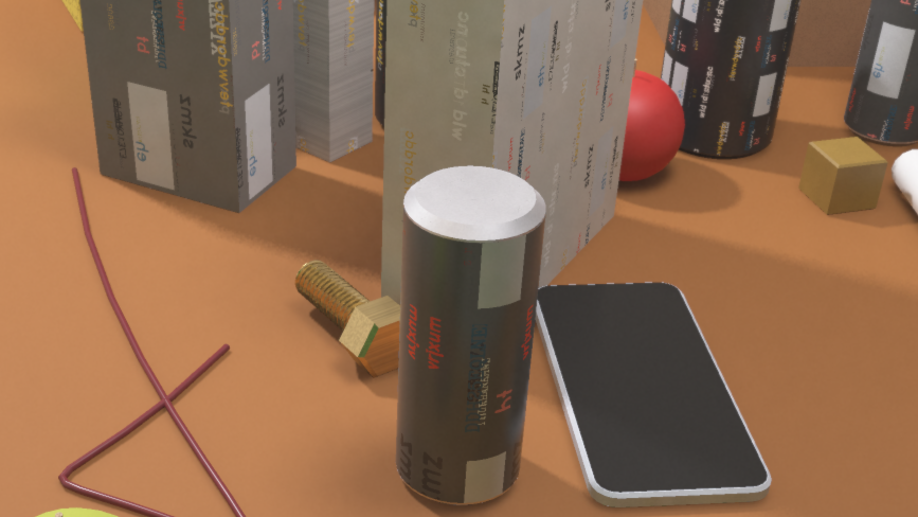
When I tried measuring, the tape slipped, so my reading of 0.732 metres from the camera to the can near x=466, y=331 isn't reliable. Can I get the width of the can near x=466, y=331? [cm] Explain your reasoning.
Depth ≈ 51.3 cm
Edges: (399, 332), (533, 339)
Apparent size = √((533 - 399)² + (339 - 332)²) = 134 px
Focal length ≈ 1330 px
Real size = depth × apparent size / focal length = 51.3 × 134 / 1330 = 5.2 cm
